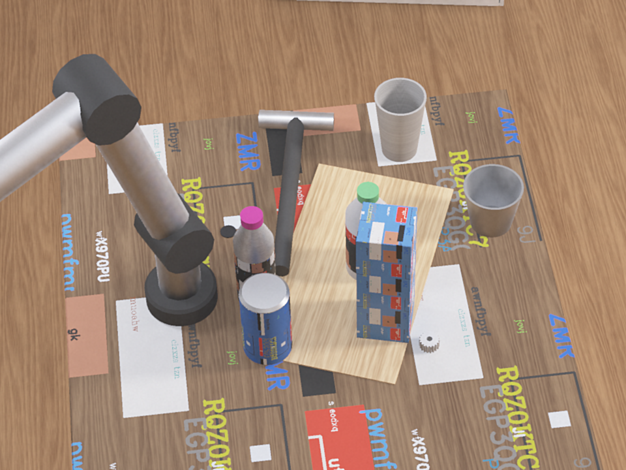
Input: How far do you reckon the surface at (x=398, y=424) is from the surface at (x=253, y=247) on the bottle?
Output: 0.3 metres
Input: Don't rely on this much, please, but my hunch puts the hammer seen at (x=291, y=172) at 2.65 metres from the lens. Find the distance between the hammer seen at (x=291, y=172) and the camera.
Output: 2.72 metres
